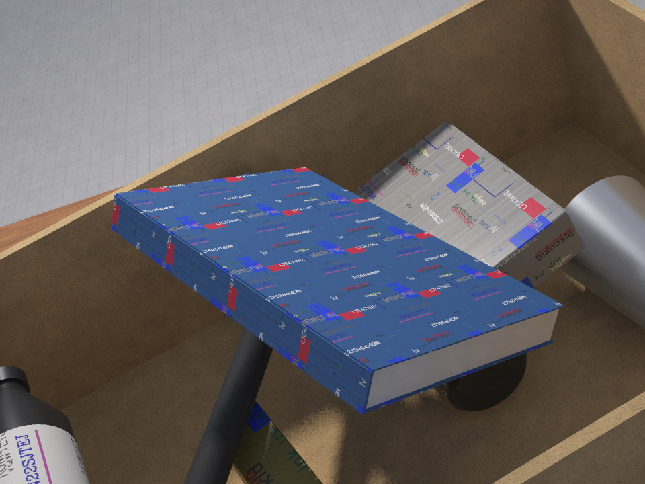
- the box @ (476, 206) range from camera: 0.708 m
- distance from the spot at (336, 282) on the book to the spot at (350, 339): 0.068 m
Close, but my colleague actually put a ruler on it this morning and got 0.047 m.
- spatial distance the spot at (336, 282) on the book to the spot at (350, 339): 0.047 m
